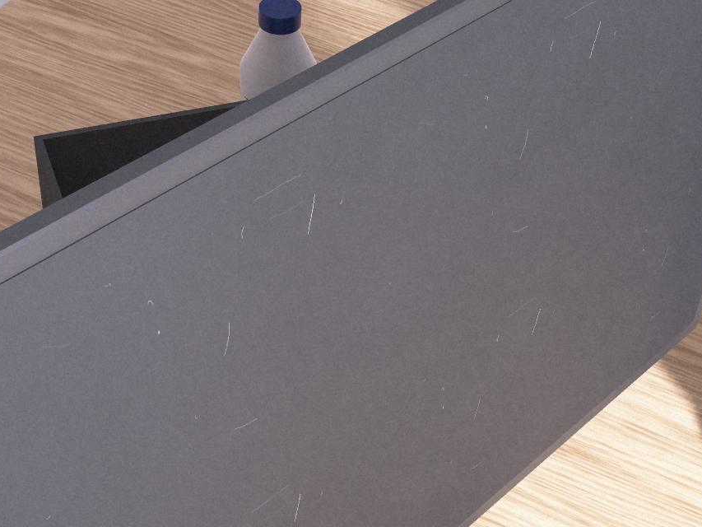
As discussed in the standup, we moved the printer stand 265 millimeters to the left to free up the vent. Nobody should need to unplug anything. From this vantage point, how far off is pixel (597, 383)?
723 millimeters.
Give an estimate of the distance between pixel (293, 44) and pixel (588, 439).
338 millimeters.
